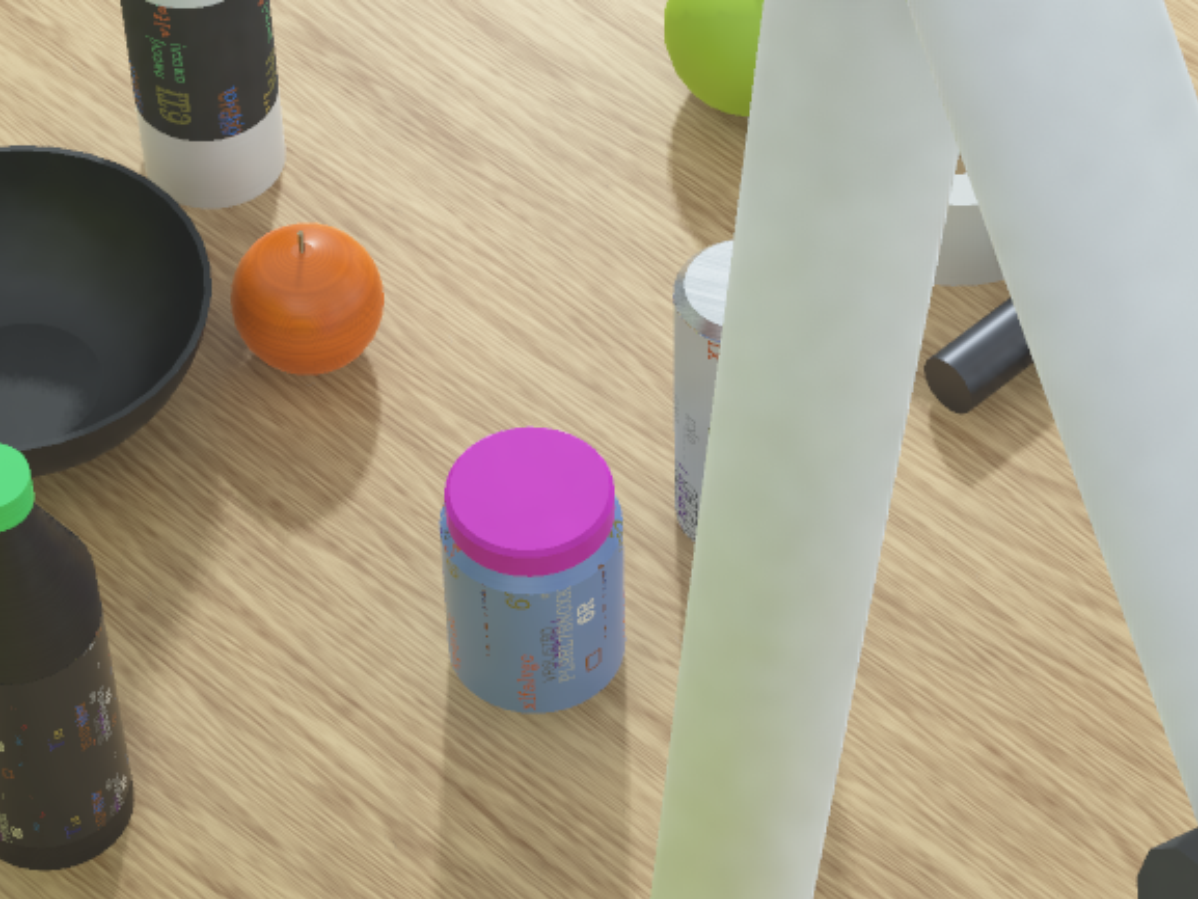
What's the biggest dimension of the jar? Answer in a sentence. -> The span of the jar along its longest direction is 0.11m.
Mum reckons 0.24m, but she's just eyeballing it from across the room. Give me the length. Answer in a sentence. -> The longest visible dimension of the jar is 0.11m.
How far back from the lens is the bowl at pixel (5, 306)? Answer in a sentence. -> The range from the camera to the bowl at pixel (5, 306) is 1.82m.
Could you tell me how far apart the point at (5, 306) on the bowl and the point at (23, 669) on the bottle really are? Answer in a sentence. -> From the point at (5, 306) on the bowl to the point at (23, 669) on the bottle it is 0.3m.
